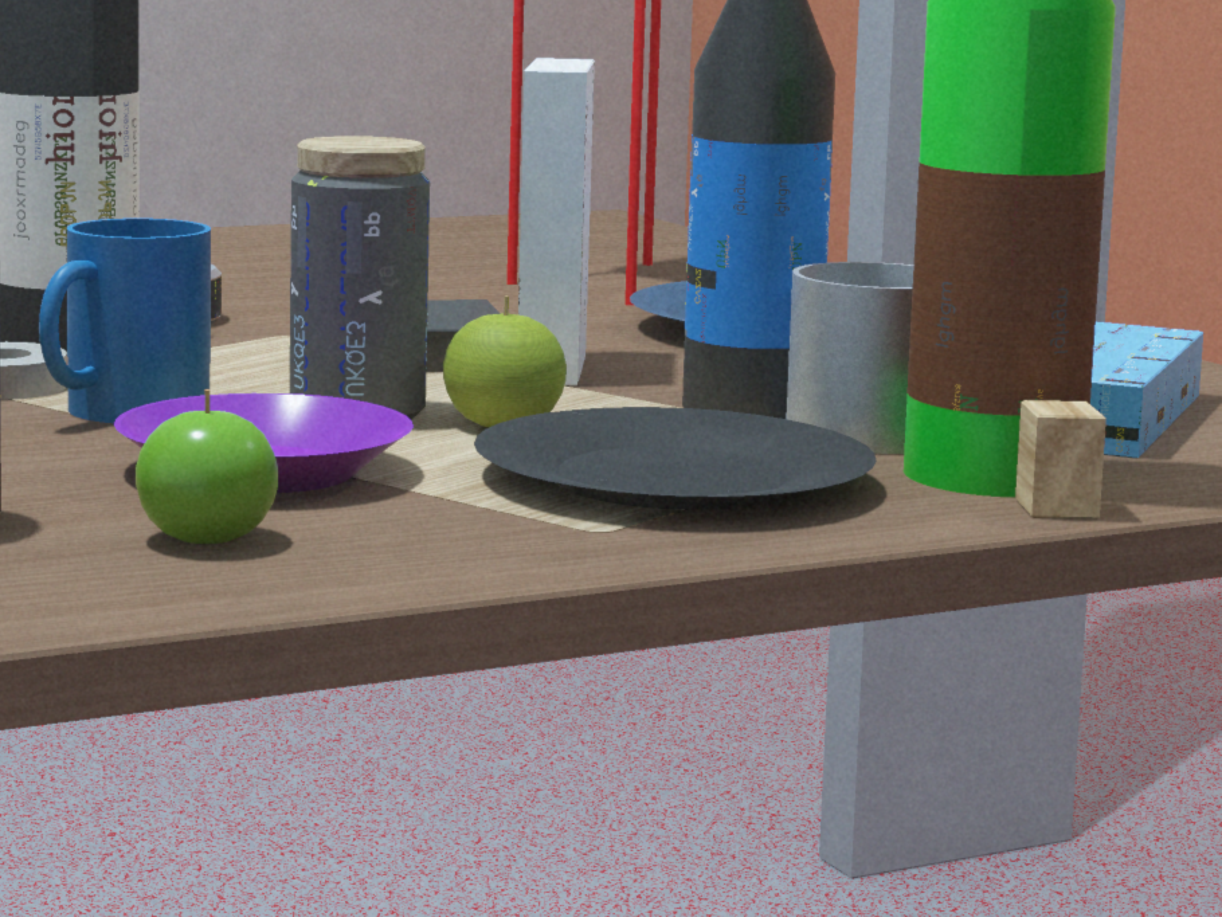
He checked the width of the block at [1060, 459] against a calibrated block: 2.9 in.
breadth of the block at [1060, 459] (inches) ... 2.9
